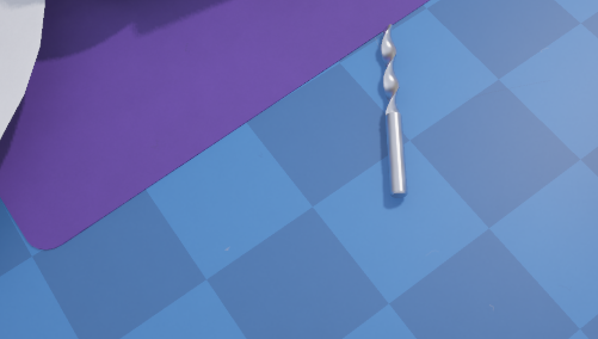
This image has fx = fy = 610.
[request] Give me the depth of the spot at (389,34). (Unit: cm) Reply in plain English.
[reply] The spot at (389,34) sits about 24.3 cm away.
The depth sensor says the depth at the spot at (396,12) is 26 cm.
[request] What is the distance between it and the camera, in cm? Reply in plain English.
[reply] No need to estimate: it's 26 cm.
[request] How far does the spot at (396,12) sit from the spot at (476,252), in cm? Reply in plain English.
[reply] I get 11.1 cm.
